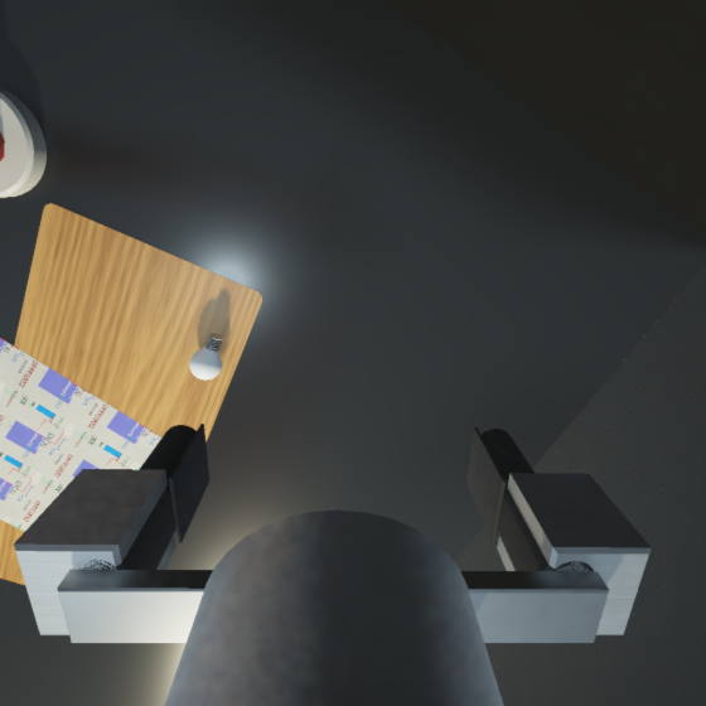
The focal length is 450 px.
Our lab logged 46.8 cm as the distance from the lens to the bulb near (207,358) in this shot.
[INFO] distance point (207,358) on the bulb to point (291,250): 14.1 cm.
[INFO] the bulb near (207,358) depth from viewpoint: 46.8 cm.
